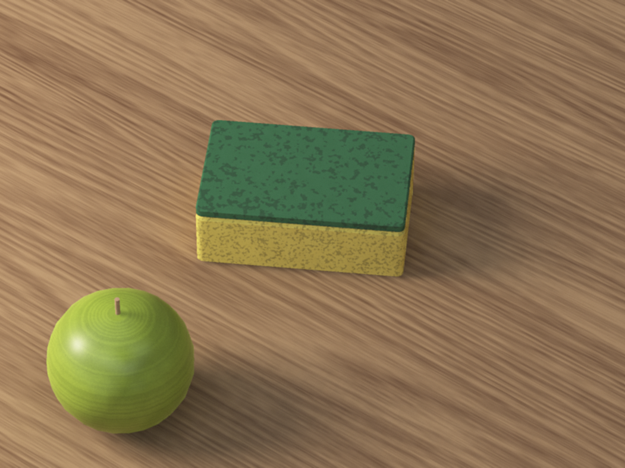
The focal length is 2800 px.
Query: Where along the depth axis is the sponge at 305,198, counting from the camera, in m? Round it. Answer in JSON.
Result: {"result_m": 1.5}
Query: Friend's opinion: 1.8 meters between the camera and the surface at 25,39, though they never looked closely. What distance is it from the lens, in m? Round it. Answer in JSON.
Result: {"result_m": 1.7}
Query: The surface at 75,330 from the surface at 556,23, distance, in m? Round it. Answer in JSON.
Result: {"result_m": 0.4}
